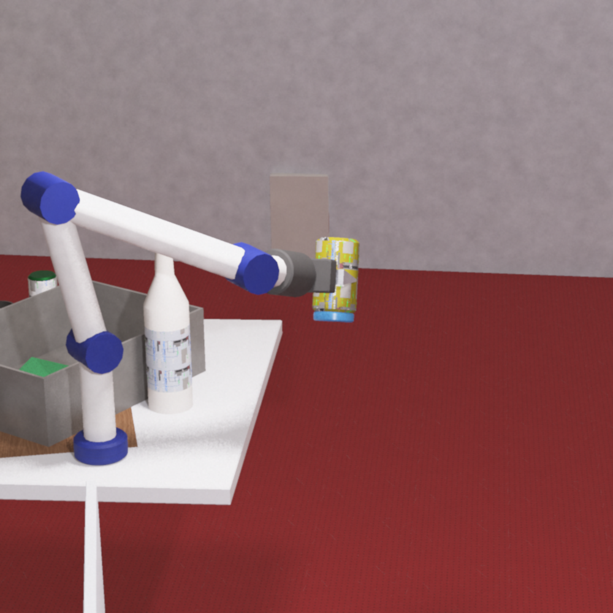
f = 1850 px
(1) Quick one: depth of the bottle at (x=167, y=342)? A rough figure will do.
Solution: 3.1 meters
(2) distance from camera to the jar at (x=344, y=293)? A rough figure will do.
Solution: 3.1 meters
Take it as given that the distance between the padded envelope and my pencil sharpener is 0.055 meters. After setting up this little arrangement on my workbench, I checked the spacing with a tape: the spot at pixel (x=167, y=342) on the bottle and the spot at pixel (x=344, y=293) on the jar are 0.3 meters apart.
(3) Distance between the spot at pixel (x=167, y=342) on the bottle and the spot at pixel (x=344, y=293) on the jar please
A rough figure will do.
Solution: 0.3 meters
